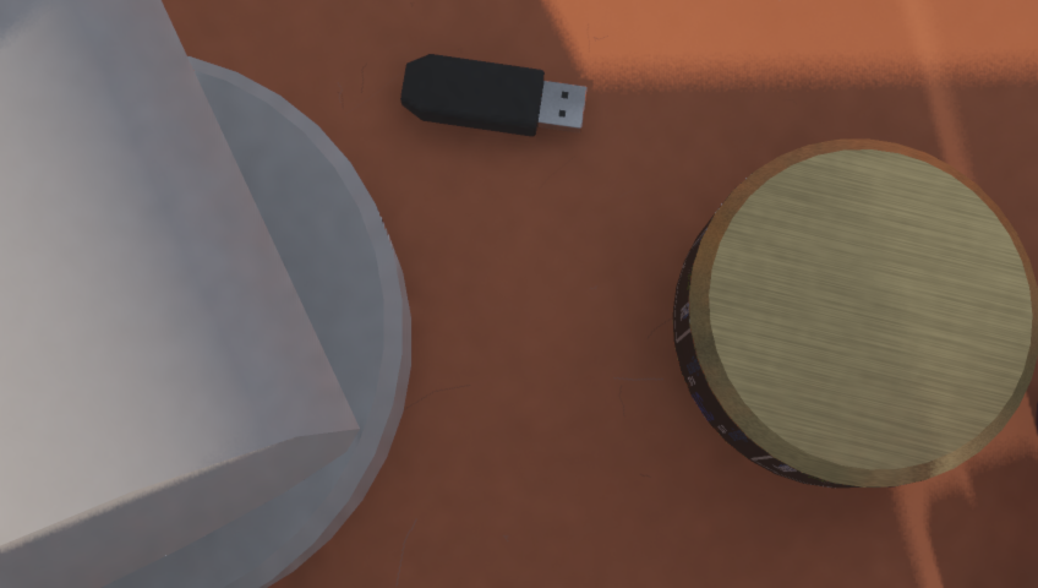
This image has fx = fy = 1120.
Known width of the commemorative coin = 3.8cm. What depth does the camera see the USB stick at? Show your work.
Physical size ≈ 1.8 cm
Endpoints: (488, 130), (498, 63)
Size in the image = sqrt((498 - 488)^2 + (130 - 63)^2) = 68 px
Depth = focal length * physical size / size in the image = 1120 * 1.8 / 68 = 29.6 cm
